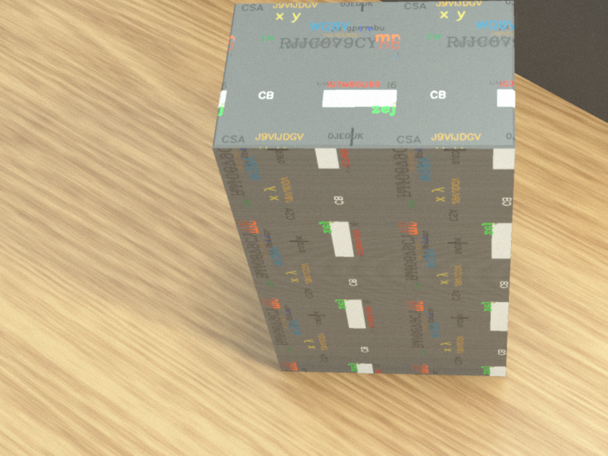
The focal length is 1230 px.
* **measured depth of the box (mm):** 400
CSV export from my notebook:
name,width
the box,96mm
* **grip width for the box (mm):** 96
